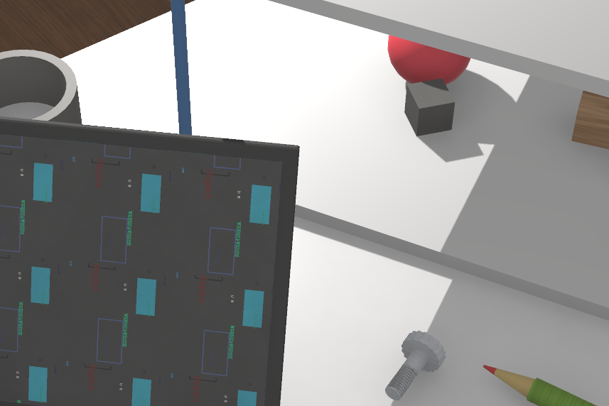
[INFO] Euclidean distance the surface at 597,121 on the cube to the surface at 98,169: 16.1 inches
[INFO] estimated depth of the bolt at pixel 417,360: 36.3 inches
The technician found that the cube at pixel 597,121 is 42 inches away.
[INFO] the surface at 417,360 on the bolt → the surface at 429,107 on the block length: 8.9 inches
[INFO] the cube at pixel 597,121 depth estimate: 42 inches
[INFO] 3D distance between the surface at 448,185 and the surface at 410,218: 1.8 inches
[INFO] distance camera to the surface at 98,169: 33.4 inches
